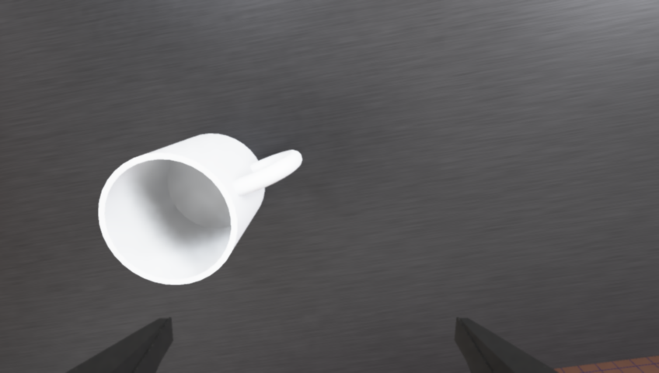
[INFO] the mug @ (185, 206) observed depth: 289 mm
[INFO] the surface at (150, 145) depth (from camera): 283 mm
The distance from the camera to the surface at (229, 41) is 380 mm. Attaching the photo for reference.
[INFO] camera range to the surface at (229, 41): 380 mm
